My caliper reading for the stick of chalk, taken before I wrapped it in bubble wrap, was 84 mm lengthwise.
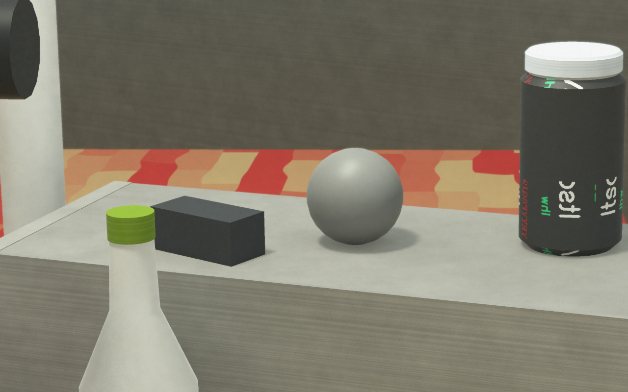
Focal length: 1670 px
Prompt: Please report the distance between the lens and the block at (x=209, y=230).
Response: 1120 mm.

